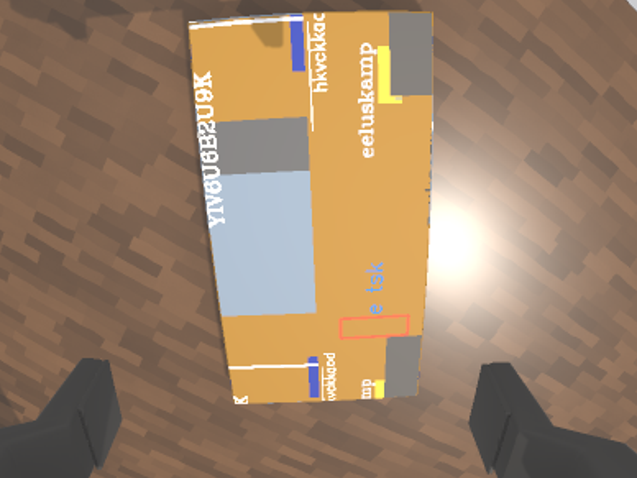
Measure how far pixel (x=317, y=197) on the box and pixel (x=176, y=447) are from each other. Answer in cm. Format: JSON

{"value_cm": 22.2}

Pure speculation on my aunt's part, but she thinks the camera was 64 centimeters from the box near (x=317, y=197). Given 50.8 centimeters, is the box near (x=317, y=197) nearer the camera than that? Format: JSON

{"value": true}

